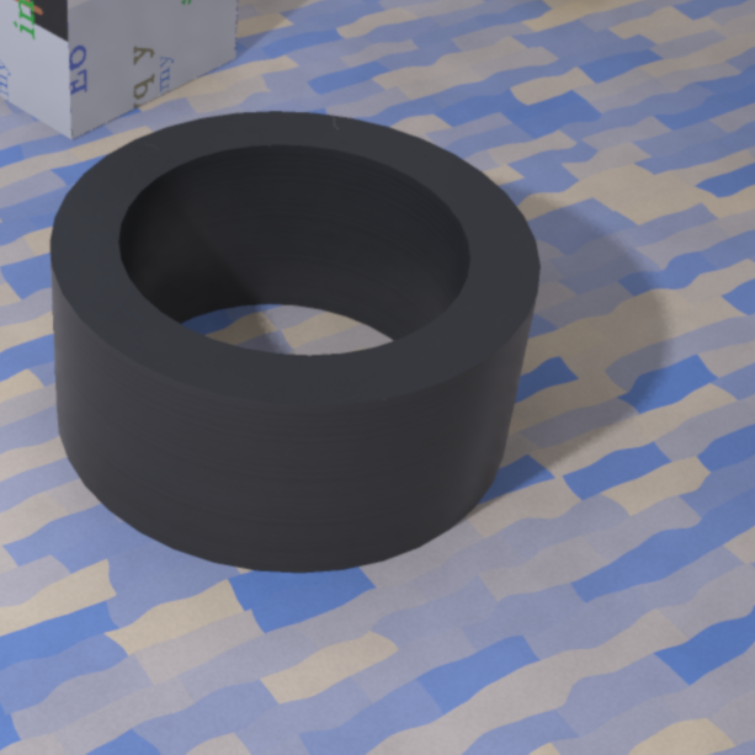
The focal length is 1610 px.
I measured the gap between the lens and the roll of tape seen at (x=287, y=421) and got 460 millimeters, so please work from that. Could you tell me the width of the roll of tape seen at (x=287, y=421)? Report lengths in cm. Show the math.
Distance ≈ 46.0 cm, as given
Edges: (51, 294), (517, 387)
Span in the image = √((517 - 51)² + (387 - 294)²) = 475 px
Physical span = distance × span in the image / focal length = 46.0 × 475 / 1610 = 13.6 cm
